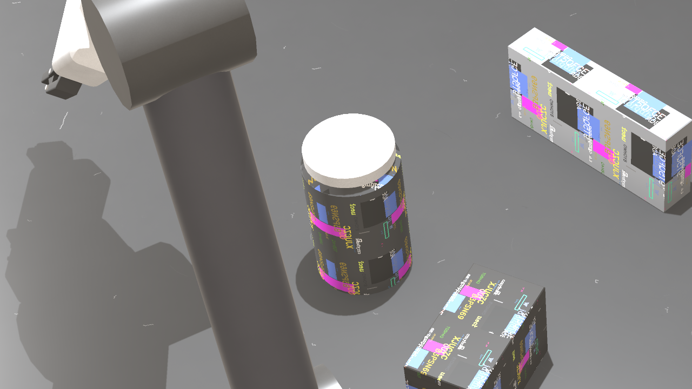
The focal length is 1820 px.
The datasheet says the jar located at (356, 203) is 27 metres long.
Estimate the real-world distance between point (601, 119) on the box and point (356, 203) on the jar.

Approx. 0.26 metres

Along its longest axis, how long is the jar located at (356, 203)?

That 27 metres doesn't fit this picture. I'd estimate 0.16 metres.

